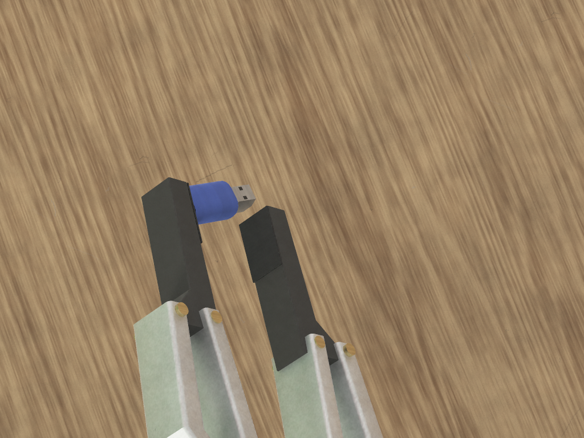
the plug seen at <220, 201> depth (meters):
0.883
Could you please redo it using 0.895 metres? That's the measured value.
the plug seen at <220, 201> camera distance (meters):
0.895
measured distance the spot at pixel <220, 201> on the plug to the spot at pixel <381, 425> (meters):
1.328
